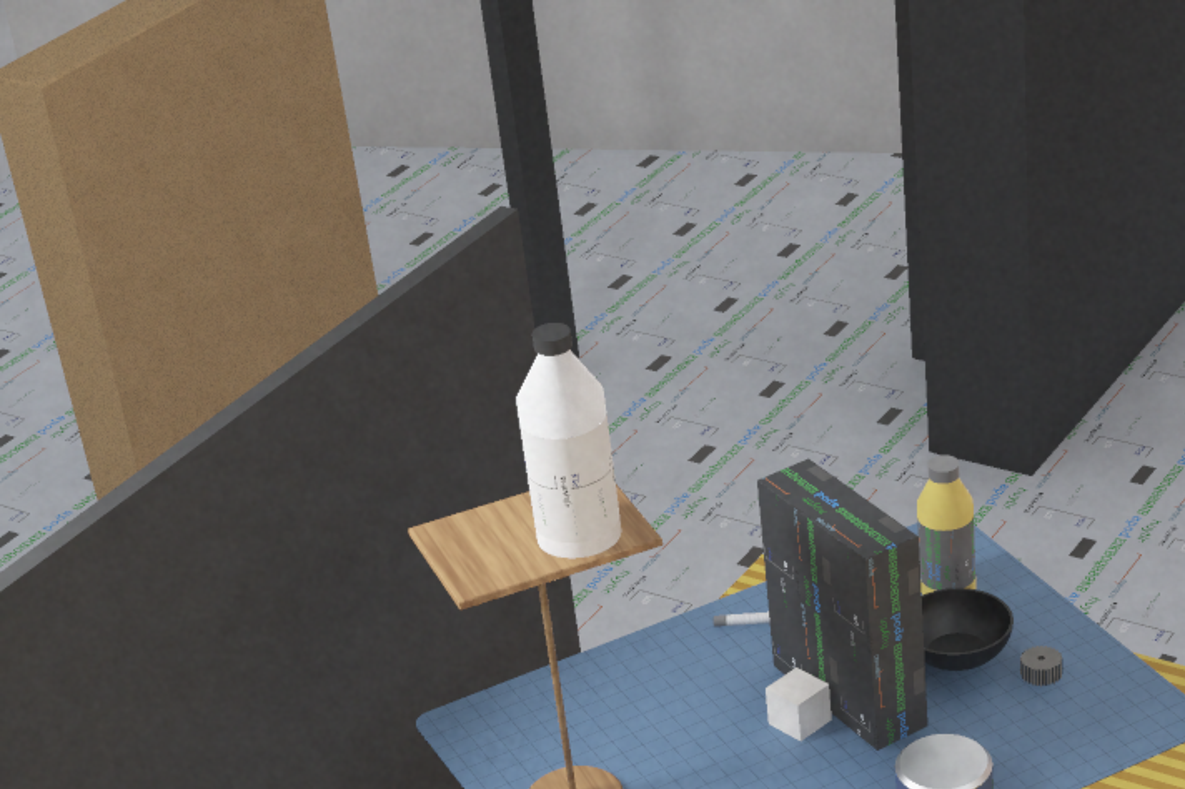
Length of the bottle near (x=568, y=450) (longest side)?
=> 0.2 m
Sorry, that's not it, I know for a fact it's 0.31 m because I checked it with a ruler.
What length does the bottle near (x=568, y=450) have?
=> 0.31 m
